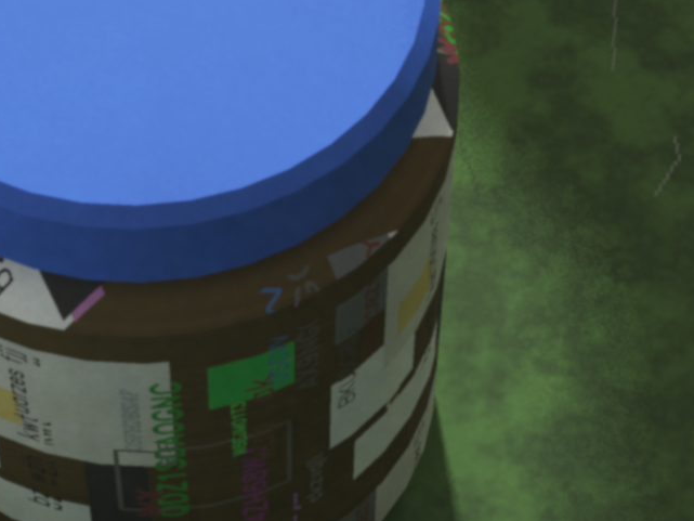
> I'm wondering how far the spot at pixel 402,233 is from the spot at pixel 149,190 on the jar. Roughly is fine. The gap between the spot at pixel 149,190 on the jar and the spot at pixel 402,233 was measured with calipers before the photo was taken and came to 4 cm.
4 cm
